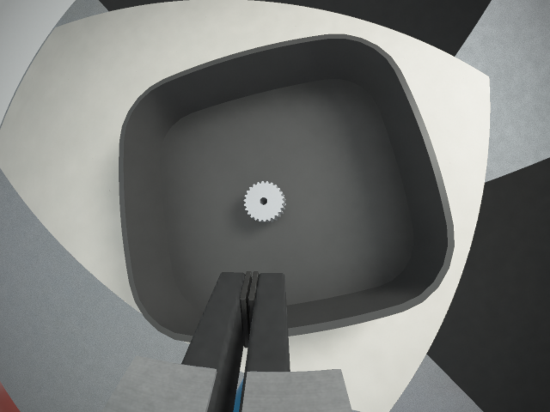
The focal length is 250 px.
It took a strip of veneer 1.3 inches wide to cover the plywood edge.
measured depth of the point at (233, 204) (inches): 11
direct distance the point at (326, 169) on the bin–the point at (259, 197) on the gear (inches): 3
